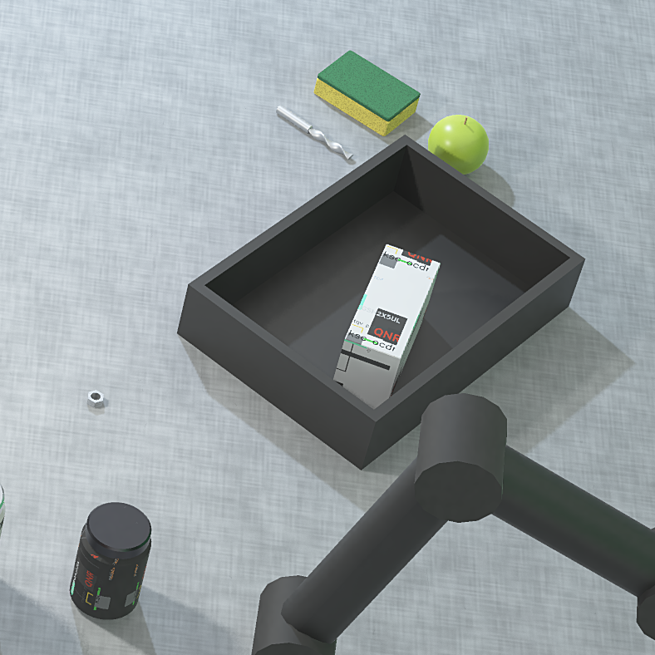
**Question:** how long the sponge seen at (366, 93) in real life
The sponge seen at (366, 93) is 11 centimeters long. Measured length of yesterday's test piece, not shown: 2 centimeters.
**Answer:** 11 centimeters.

